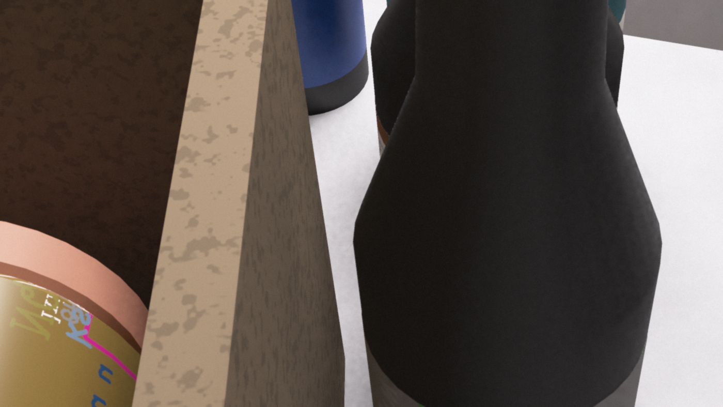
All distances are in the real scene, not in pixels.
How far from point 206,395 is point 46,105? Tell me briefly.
The distance is about 13.5cm.

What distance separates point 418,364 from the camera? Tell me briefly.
Maybe 20.7cm.

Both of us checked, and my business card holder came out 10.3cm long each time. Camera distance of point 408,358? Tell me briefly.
That's 20.8cm.

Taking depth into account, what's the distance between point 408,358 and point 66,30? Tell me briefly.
11.2cm or so.

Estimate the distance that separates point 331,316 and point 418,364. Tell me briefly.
I'd say 12cm.

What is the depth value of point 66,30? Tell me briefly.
Maybe 25.1cm.

